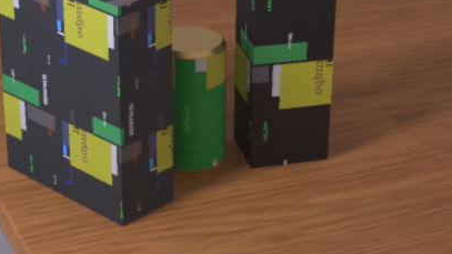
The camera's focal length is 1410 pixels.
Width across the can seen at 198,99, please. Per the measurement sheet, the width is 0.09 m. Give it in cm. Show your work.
Actual span = 9.0 cm (your figure)
So the width is 9.0 cm.
